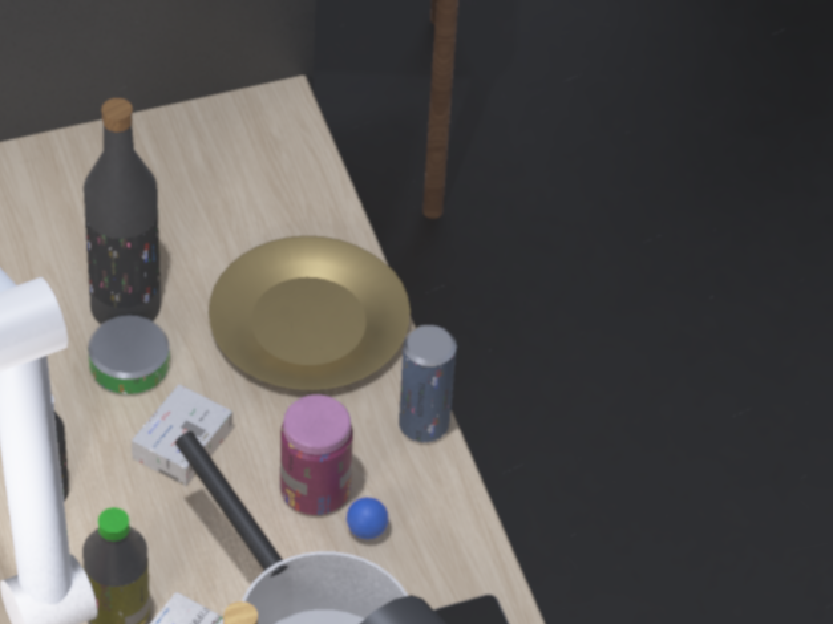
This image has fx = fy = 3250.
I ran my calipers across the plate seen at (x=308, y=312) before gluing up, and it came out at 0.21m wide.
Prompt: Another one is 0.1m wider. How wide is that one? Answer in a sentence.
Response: That comes to 0.31m.

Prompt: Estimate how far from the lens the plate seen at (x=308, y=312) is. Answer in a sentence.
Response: That's 3.44m.

